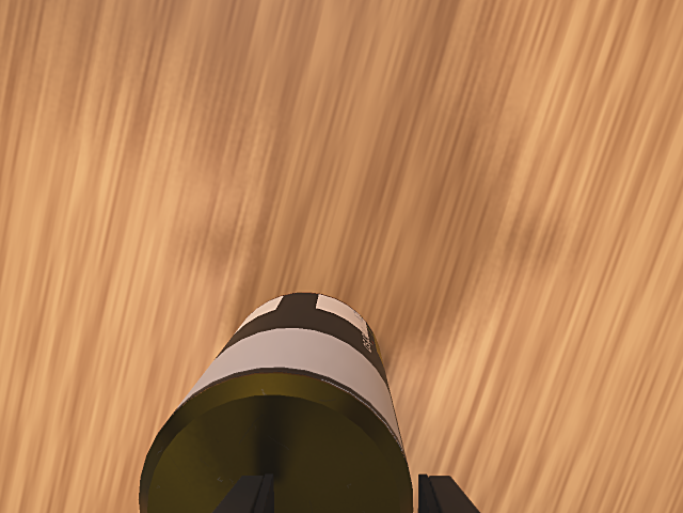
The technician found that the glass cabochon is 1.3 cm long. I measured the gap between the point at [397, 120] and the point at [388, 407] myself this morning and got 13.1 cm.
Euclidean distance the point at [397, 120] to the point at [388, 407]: 13.1 cm
